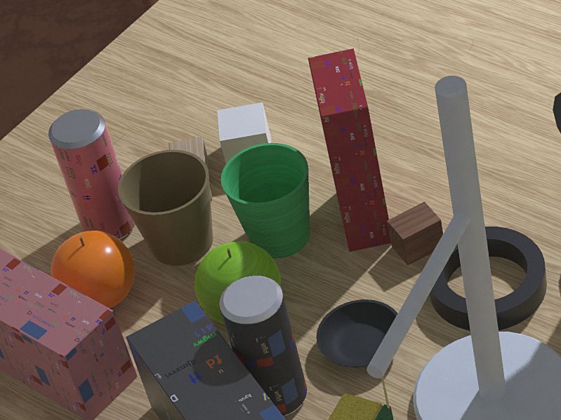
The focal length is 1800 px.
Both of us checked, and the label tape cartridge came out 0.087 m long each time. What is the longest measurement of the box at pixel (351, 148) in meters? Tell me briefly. Estimated 0.19 m.
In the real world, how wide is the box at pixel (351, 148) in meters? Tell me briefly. Somewhere near 0.04 m.
